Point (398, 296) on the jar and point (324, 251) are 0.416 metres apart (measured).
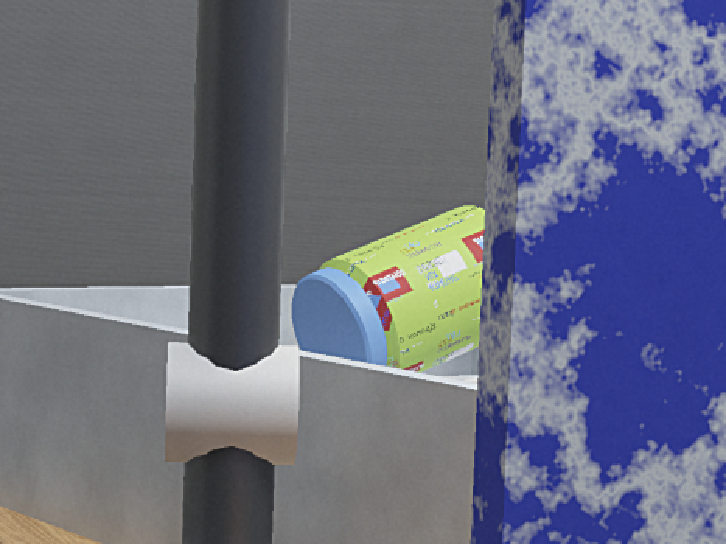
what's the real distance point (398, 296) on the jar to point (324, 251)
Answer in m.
0.416 metres
